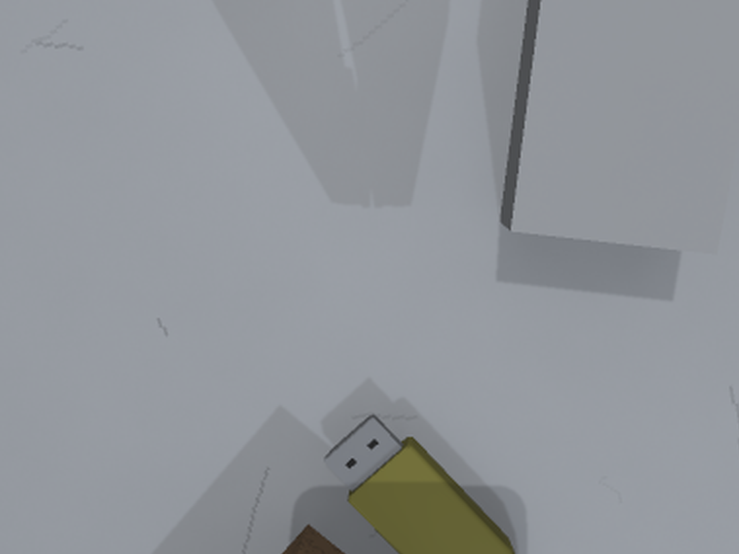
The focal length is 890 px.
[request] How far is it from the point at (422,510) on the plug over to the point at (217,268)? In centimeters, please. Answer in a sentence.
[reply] In the real scene, the point at (422,510) on the plug and the point at (217,268) are separated by 6.5 centimetres, point to point.
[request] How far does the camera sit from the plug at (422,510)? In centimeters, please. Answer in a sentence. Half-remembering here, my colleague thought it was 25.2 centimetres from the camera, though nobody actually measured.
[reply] The plug at (422,510) is at a depth of 17.8 centimetres.
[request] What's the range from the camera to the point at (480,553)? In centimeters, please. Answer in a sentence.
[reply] The camera is separated from the point at (480,553) by 17.8 centimetres.
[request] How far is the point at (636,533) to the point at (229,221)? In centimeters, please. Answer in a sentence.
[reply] The distance from the point at (636,533) to the point at (229,221) is 10.8 centimetres.
